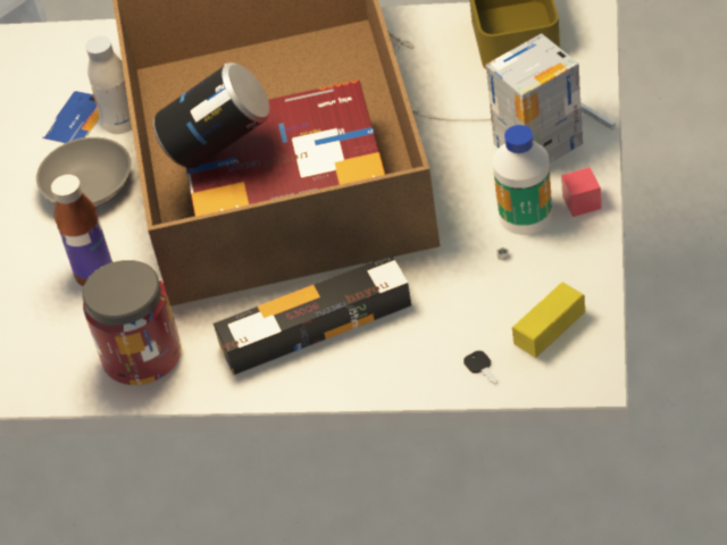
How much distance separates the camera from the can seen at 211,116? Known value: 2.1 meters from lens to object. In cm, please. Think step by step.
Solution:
Distance from the camera = 210.0 cm (from the question)
There's nothing to calculate: the depth is 210.0 cm.
